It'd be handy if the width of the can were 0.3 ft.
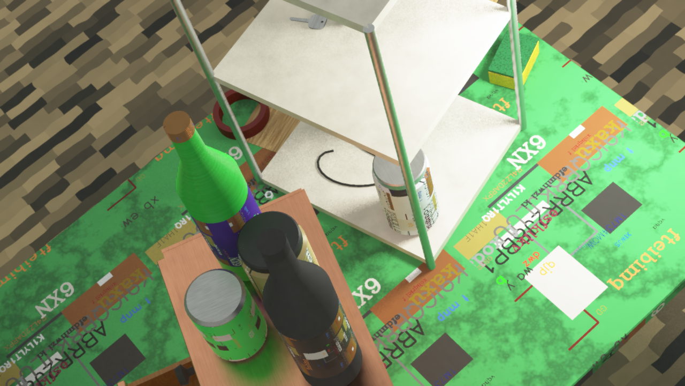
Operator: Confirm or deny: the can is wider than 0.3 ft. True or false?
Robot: false
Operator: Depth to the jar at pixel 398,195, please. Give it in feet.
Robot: 5.6
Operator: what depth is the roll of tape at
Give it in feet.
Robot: 6.5
